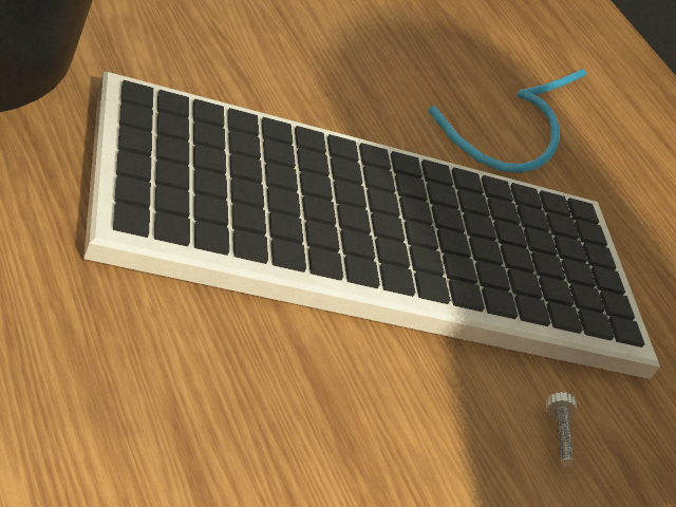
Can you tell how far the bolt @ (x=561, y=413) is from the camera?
Maybe 56.9 centimeters.
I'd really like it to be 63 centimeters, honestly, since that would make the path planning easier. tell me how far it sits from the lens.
56.9 centimeters from the camera.
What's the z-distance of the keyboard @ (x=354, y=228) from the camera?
59.8 centimeters or so.
